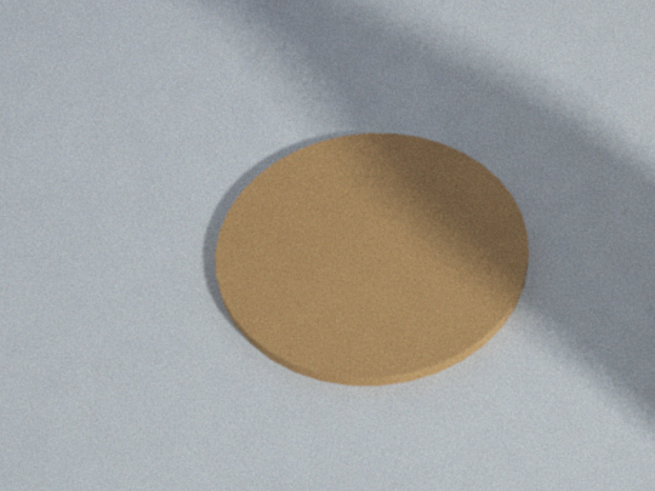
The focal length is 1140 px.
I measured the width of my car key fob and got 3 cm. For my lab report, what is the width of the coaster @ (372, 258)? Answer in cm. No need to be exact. 8 cm
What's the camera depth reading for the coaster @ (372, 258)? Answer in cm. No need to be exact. 31 cm
